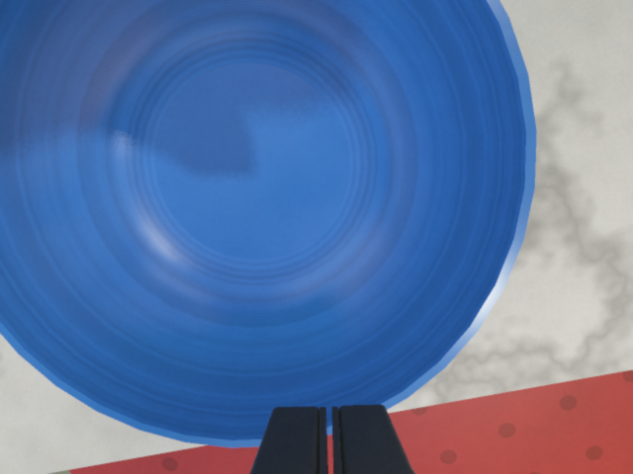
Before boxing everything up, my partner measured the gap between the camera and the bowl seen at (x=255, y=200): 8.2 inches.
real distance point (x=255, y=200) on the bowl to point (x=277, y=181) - 0.5 inches.
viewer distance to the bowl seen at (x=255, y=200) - 8.2 inches.
